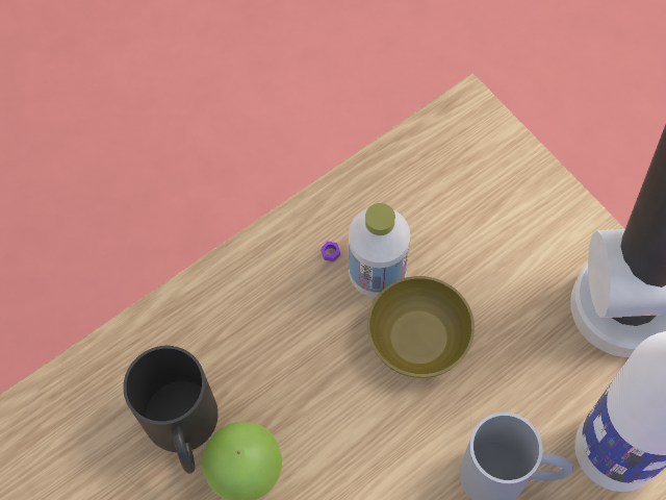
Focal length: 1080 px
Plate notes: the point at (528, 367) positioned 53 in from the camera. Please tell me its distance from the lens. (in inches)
53 in

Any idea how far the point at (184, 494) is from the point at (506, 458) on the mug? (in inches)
about 15.2 in

